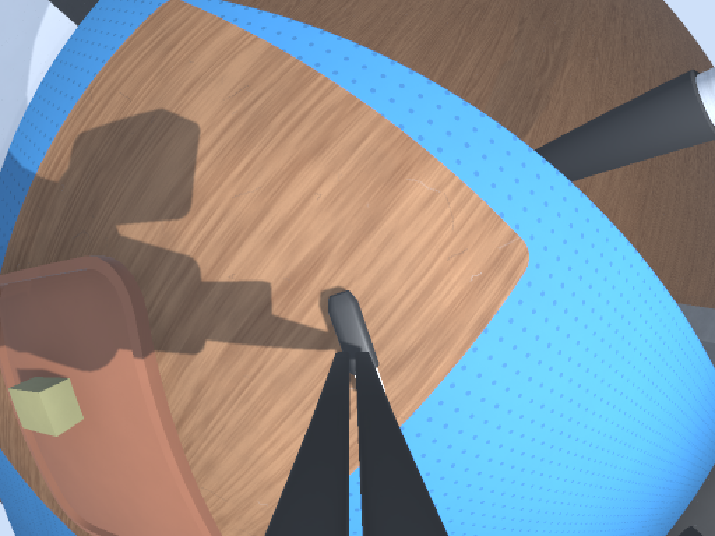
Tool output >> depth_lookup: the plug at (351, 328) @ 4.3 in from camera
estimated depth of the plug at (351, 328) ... 4.3 in
